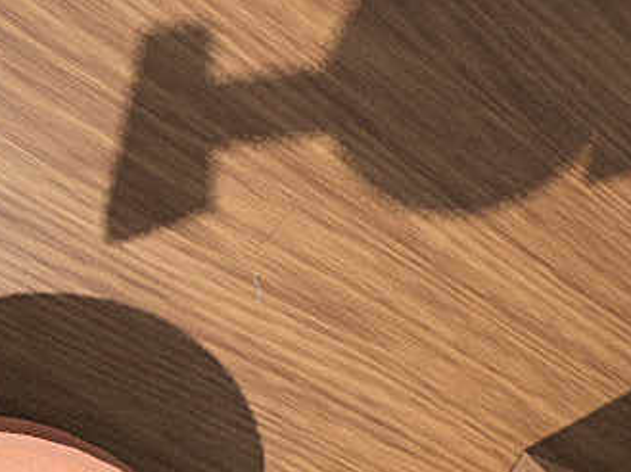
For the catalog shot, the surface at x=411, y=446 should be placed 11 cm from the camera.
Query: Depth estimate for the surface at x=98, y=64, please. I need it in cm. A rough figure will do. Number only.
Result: 16
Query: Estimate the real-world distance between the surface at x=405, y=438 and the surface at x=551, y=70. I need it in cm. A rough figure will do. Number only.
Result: 10
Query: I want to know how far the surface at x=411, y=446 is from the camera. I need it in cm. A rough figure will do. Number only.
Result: 21
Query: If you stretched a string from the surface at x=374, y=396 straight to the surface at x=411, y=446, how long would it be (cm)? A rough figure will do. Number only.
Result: 2
